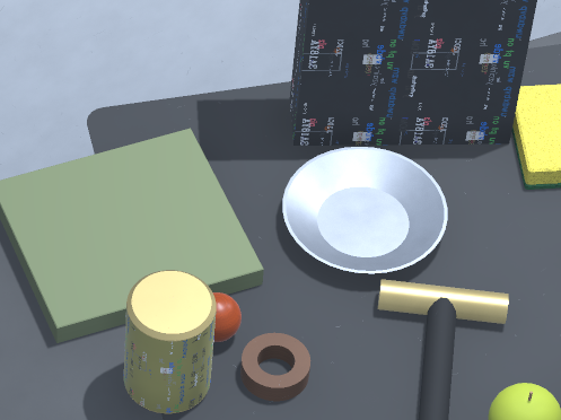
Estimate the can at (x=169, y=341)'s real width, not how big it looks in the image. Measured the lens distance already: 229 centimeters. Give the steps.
Distance ≈ 229.0 cm (given)
Edge pixels: (125, 339), (212, 344)
Size in pixels = √((212 − 125)² + (344 − 339)²) = 87 px
Focal length ≈ 2920 px
True size = distance × size in pixels ÷ focal length = 229.0 × 87 ÷ 2920 = 6.8 cm
